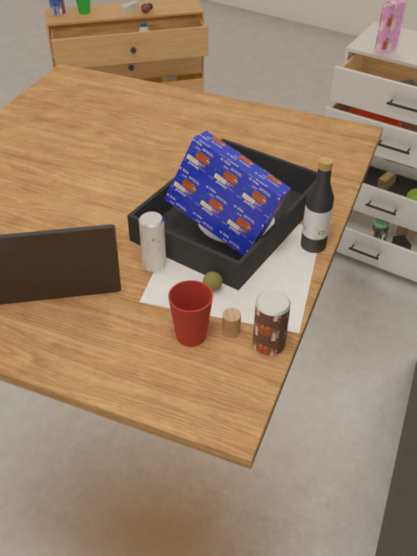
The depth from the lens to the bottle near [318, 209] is 4.7 feet.
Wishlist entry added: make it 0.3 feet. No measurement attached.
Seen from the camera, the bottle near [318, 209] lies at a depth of 4.7 feet.
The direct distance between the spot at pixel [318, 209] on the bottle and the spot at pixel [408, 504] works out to 2.2 feet.
